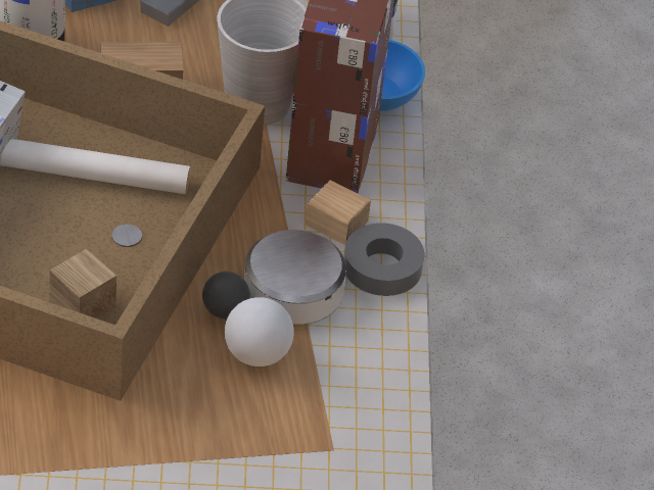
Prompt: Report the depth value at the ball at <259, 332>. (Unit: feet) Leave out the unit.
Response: 6.8

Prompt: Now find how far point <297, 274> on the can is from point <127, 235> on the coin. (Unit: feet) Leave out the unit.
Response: 0.5

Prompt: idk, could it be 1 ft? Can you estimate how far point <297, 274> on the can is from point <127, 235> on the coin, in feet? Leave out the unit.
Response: 0.5

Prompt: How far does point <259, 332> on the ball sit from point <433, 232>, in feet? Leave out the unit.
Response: 4.9

